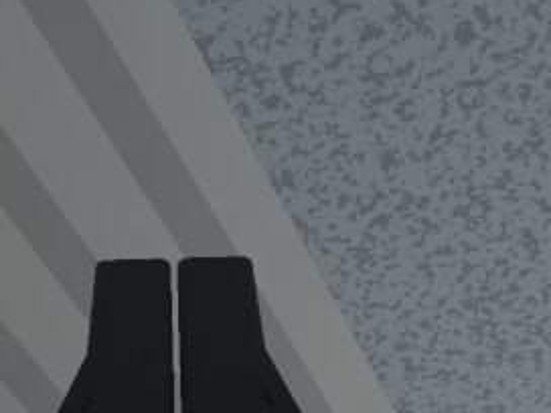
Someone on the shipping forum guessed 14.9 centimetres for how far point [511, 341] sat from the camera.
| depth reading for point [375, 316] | 30.9 centimetres |
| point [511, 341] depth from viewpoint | 32.3 centimetres |
